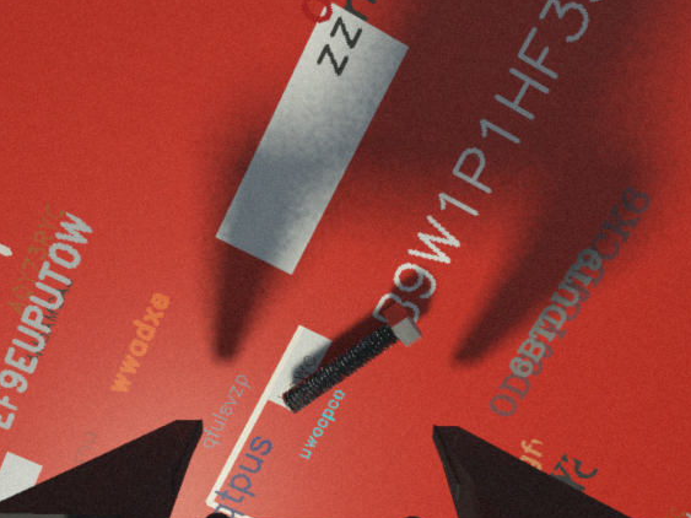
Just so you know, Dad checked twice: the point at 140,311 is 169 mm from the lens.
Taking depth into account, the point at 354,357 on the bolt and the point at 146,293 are 77 mm apart.
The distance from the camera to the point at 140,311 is 169 mm.
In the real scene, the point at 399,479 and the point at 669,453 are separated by 107 mm, point to point.
